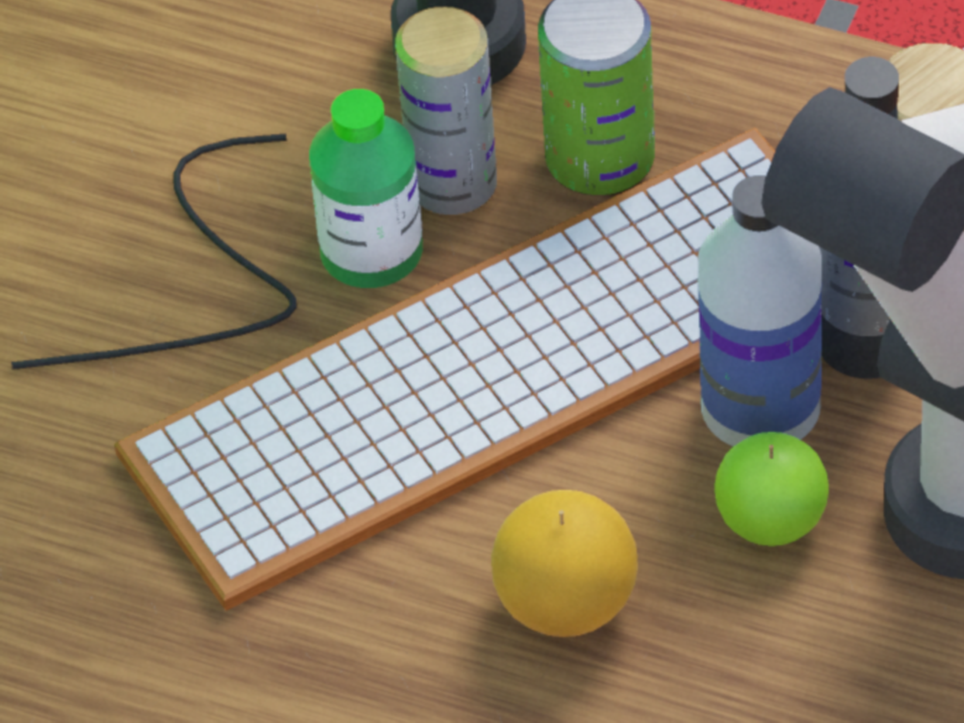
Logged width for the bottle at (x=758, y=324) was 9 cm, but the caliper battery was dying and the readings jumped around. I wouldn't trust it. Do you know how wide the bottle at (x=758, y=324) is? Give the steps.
Depth ≈ 277.1 cm
Endpoints: (699, 310), (820, 310)
Size in the image = 820 - 699 = 121 px
Focal length ≈ 4970 px
Physical size = depth · size in the image / focal length = 277.1 · 121 / 4970 = 6.7 cm
